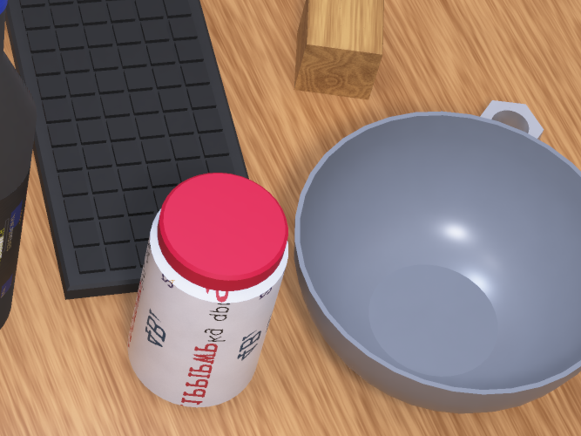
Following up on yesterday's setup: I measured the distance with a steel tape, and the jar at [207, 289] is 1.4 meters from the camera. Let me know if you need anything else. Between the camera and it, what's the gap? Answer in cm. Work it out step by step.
Depth ≈ 140.0 cm (as stated)
No estimate is needed, so the answer is 140.0 cm.
